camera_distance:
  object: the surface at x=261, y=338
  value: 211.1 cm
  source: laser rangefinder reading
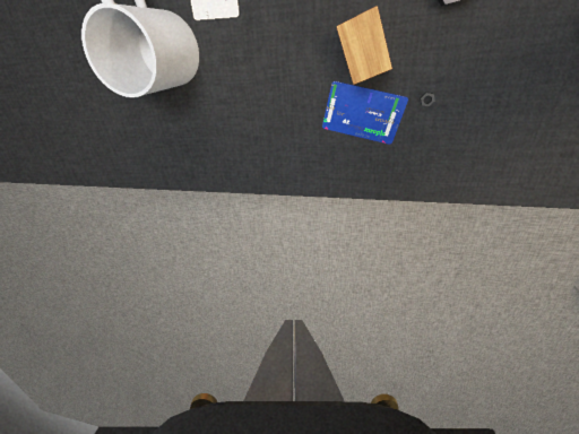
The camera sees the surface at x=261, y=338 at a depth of 211.1 cm.
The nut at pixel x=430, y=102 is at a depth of 31.2 cm.
